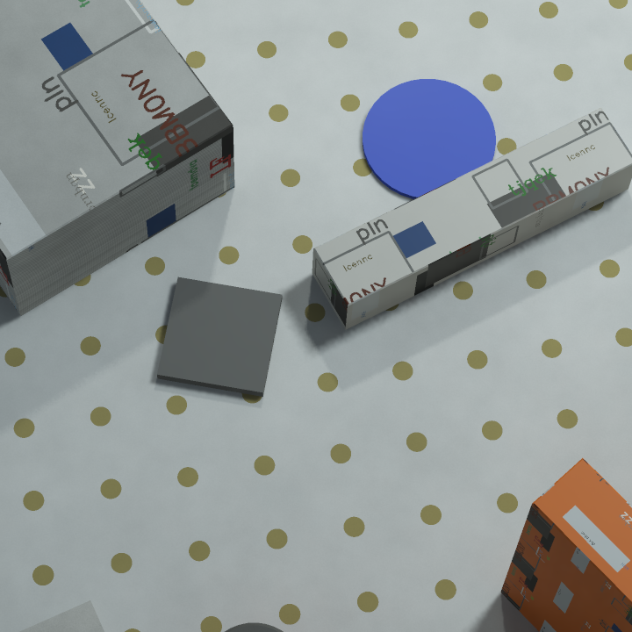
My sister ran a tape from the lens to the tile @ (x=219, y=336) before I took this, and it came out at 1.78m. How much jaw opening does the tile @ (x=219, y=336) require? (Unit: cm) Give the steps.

Depth ≈ 178.0 cm (given)
Edges: (167, 327), (272, 345)
Apparent size = √((272 - 167)² + (345 - 327)²) = 107 px
Focal length ≈ 2330 px
Actual size = depth · apparent size / focal length = 178.0 · 107 / 2330 = 8.2 cm
